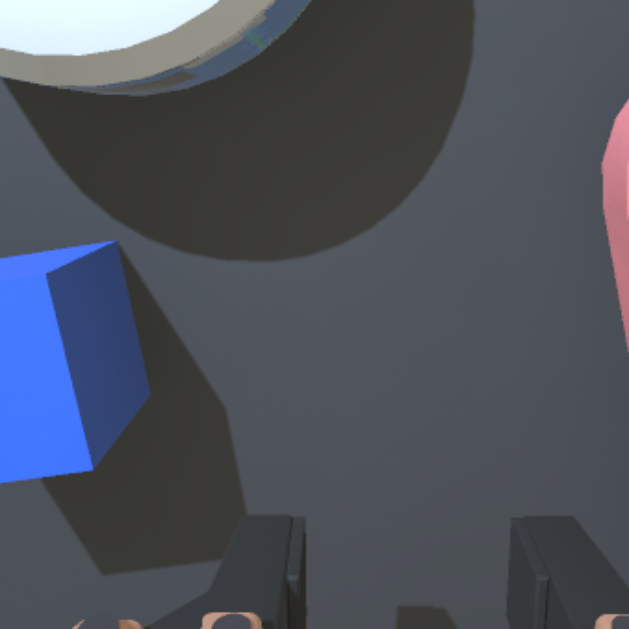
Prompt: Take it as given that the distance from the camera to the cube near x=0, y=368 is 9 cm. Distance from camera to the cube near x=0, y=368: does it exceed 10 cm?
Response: No

